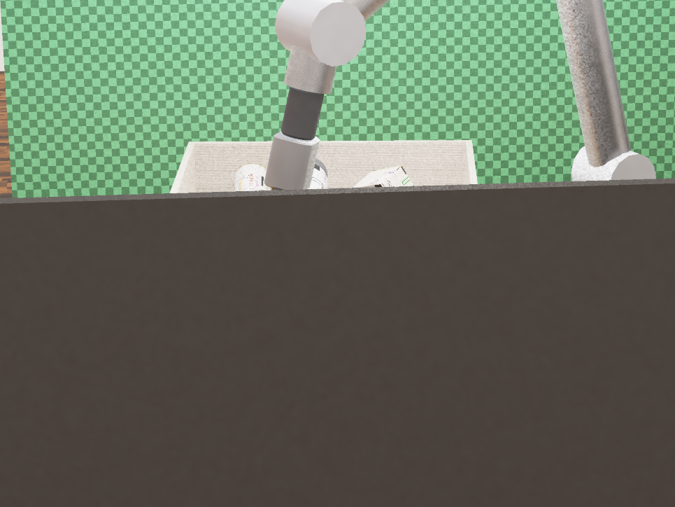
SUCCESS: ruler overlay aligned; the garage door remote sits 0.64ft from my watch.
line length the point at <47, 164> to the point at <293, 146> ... 3ft
